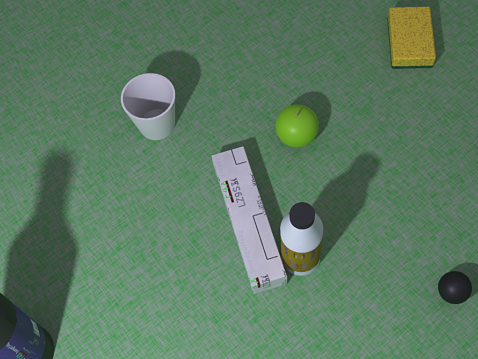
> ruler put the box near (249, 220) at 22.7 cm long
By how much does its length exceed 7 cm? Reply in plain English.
Going by the figure you gave, it's 15.7 cm.
